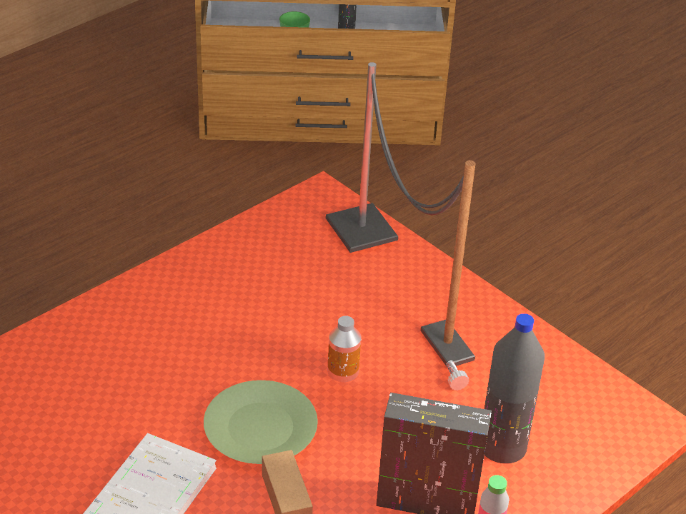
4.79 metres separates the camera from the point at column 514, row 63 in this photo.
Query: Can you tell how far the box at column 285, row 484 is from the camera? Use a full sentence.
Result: The box at column 285, row 484 sits 2.32 metres from the camera.
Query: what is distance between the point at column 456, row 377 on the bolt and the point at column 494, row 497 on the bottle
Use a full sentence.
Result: Taking depth into account, the point at column 456, row 377 on the bolt and the point at column 494, row 497 on the bottle are 0.38 metres apart.
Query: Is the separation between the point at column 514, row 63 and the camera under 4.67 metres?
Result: No
